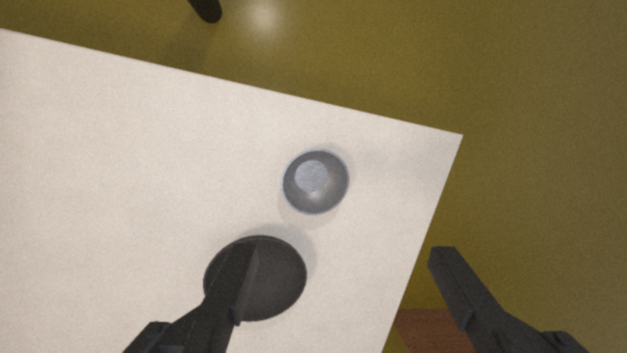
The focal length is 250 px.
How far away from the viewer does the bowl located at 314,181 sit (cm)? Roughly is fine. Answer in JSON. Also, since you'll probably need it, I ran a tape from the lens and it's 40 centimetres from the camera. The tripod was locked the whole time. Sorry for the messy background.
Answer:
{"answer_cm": 40}
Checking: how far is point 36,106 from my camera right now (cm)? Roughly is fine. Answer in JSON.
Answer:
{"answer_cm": 30}
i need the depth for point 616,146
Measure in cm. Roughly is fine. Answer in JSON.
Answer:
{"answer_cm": 179}
